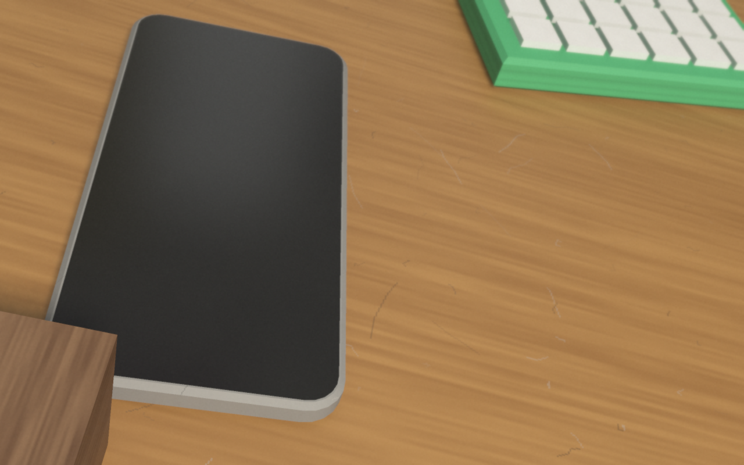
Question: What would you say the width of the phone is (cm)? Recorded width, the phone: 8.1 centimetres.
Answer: 8.1 centimetres

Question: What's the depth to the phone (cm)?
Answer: 28.6 centimetres

